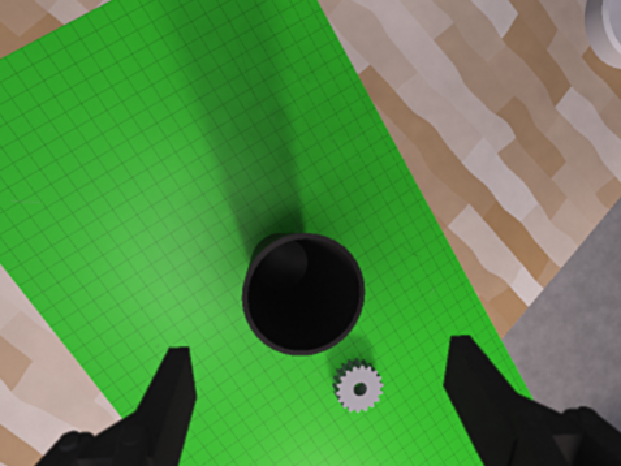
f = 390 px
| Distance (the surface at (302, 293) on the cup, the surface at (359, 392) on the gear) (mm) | 109 |
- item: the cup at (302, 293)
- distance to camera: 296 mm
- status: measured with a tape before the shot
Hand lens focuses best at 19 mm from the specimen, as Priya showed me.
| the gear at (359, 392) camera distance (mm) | 334 |
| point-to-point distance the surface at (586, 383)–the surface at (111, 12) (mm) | 1862 |
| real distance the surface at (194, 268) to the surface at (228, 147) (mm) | 99 |
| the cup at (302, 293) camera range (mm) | 296 |
